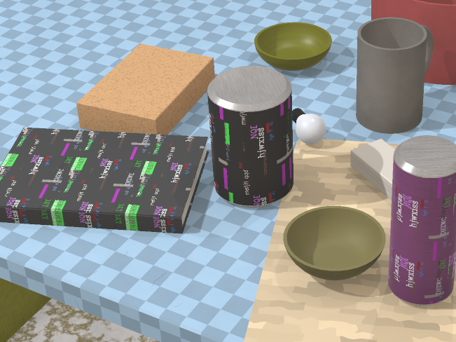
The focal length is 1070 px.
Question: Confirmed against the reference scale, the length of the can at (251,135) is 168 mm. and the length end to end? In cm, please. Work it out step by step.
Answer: Physical span ≈ 16.8 cm (given)
There's nothing to calculate: the length is 16.8 cm.
